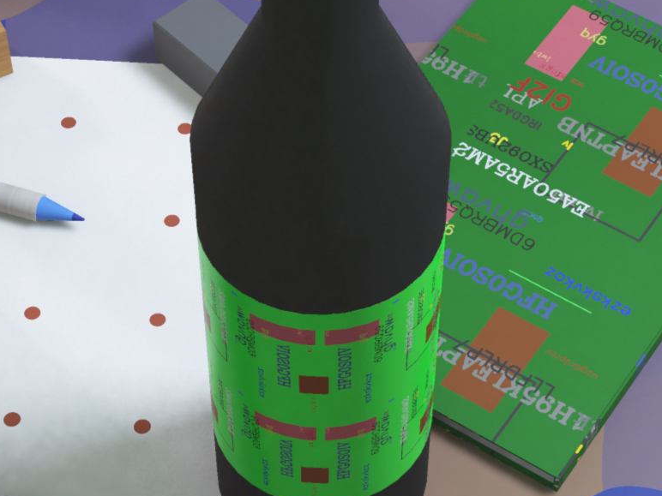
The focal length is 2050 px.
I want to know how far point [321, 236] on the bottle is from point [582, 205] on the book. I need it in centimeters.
Around 25.5 cm
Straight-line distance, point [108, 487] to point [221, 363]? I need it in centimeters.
Around 11 cm
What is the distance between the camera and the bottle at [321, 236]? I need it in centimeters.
Around 57.1 cm
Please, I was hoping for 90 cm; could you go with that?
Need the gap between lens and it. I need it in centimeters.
Around 57.1 cm
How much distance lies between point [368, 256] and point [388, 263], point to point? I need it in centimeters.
Around 1 cm
